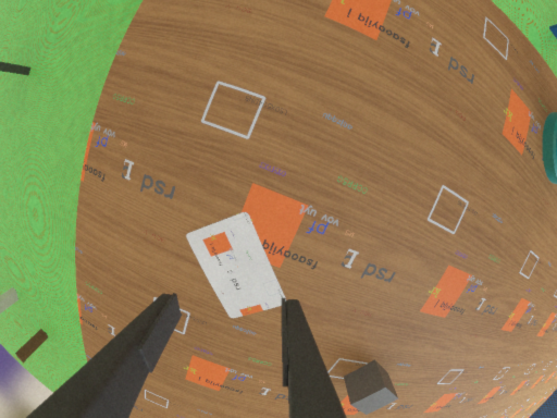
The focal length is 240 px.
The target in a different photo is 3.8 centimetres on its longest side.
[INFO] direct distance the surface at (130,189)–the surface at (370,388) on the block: 28.9 centimetres
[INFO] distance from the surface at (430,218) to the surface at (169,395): 37.6 centimetres
